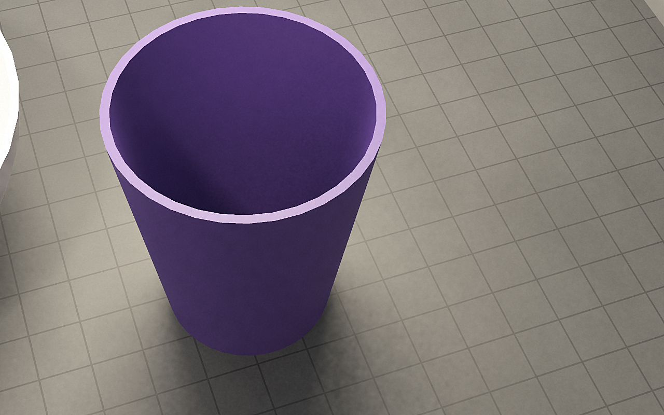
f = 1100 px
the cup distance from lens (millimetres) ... 410
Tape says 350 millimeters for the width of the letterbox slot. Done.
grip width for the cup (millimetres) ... 85
